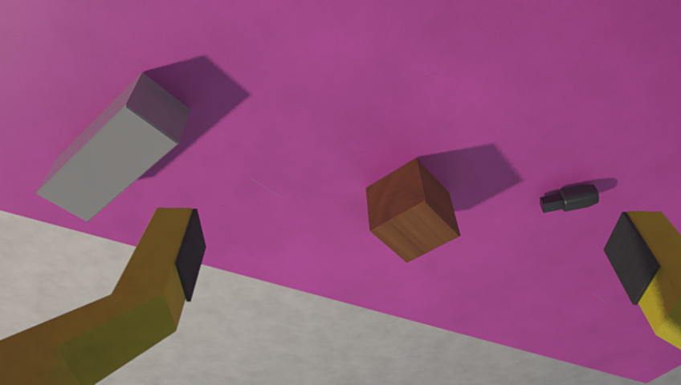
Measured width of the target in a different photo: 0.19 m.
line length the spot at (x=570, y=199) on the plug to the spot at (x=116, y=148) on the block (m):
0.252
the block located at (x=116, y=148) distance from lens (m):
0.244
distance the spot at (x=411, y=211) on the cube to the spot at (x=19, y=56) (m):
0.206
